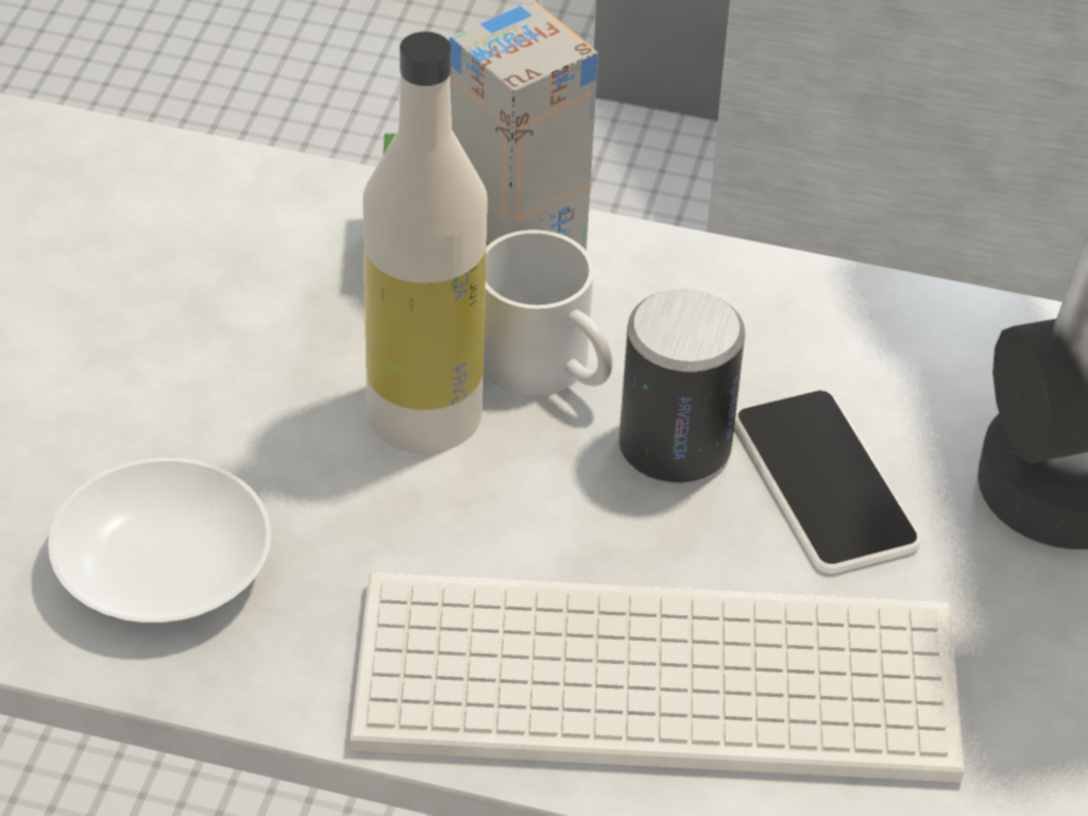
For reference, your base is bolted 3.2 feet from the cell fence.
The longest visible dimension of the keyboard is 1.2 feet.
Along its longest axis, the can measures 0.4 feet.
